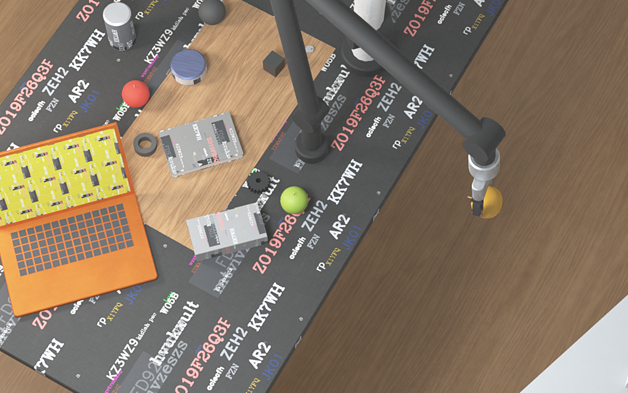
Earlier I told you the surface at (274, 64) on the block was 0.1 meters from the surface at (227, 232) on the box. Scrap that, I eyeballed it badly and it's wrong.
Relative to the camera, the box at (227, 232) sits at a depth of 3.6 meters.
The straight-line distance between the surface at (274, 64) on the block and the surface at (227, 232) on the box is 0.4 meters.
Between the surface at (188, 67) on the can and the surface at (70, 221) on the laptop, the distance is 0.5 meters.
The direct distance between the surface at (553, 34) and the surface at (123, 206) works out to 1.7 meters.
